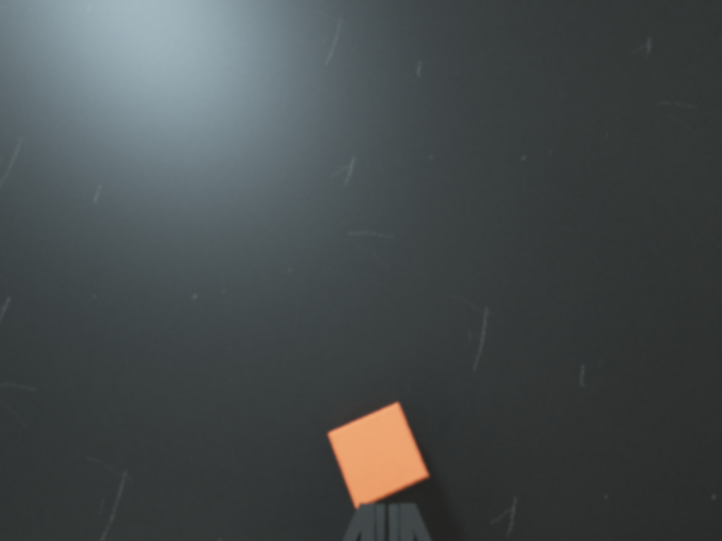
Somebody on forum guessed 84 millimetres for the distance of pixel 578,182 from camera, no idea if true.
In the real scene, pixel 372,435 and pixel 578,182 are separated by 162 millimetres, point to point.
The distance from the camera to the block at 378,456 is 236 millimetres.
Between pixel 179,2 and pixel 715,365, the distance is 332 millimetres.
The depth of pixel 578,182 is 293 millimetres.
